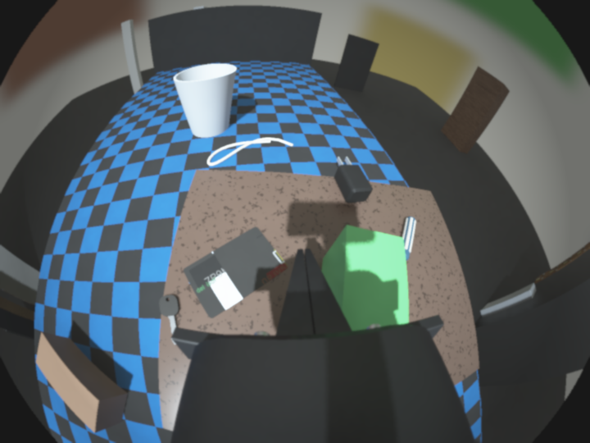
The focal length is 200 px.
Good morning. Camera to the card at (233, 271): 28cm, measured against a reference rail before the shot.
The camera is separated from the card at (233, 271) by 28cm.
